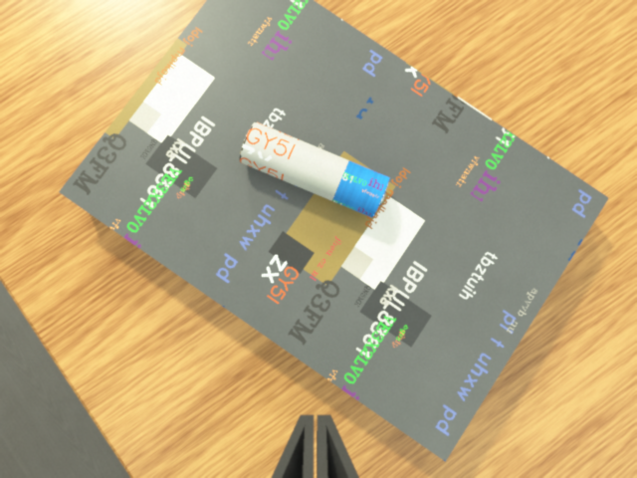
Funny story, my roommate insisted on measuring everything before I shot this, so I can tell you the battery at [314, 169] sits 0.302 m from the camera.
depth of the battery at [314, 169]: 0.302 m
